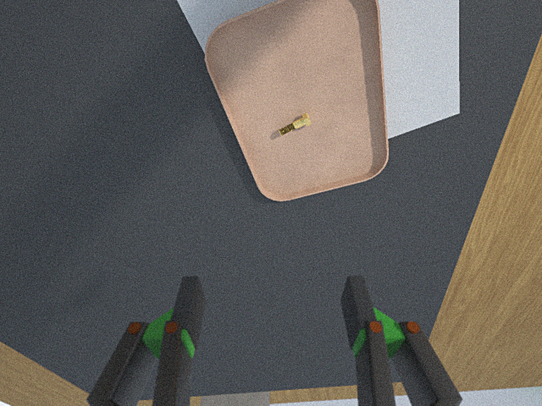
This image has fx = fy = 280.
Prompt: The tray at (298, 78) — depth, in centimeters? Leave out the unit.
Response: 33.6

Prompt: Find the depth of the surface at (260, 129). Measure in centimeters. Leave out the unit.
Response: 37.7

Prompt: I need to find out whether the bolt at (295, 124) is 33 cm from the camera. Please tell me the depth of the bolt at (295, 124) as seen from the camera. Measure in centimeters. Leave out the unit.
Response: 36

